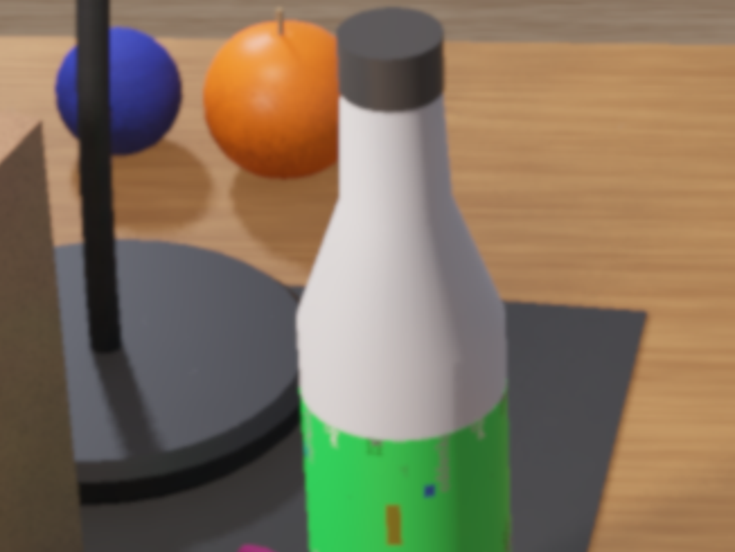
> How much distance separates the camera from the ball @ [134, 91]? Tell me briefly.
Approximately 148 cm.
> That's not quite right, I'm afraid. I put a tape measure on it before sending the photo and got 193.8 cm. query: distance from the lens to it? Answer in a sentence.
That's 193.8 cm.
